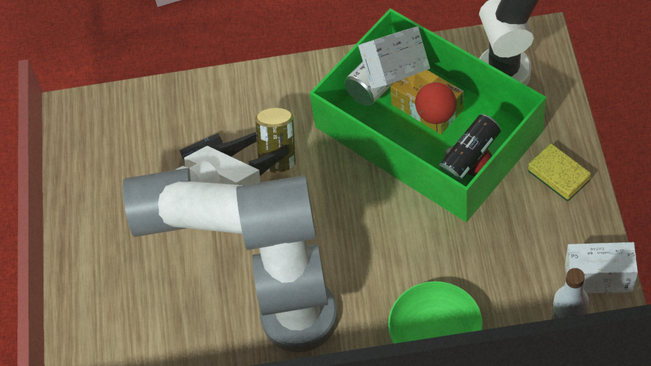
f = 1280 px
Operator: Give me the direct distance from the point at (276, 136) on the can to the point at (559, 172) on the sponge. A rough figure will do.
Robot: 0.6m
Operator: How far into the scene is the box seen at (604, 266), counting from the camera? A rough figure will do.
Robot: 2.3m
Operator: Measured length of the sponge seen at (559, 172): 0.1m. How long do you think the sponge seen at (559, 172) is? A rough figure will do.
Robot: 0.1m
